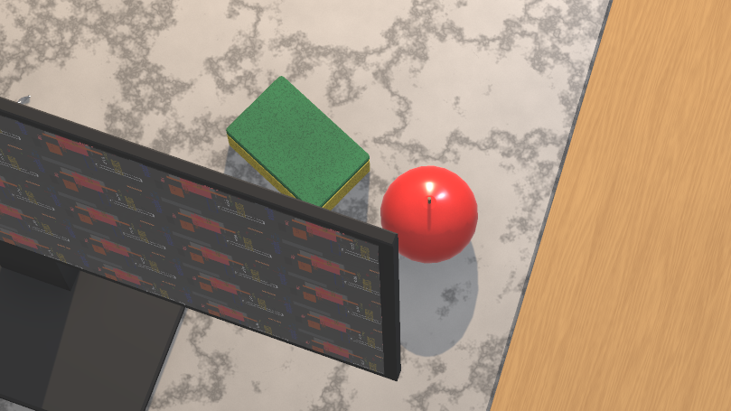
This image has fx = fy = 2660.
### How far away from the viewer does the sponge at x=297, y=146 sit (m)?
It's about 1.96 metres away.

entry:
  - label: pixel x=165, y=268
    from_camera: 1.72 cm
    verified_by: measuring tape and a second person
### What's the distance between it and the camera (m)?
About 1.72 metres, going by the photo. Is 1.72 cm a typo?

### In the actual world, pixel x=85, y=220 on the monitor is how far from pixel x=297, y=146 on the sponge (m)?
Close to 0.32 metres.

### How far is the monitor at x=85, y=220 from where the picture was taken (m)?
1.67 metres from the camera.

